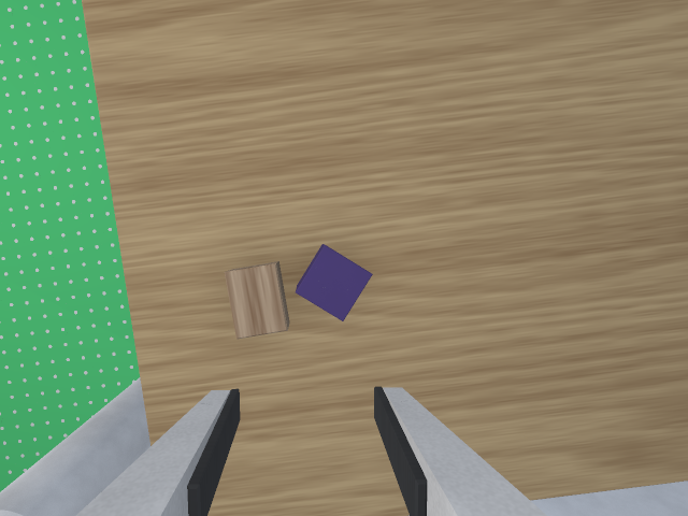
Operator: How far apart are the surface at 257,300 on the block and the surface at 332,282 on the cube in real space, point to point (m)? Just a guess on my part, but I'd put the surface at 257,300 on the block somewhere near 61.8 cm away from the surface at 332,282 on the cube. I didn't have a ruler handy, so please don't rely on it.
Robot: Around 0.062 m.
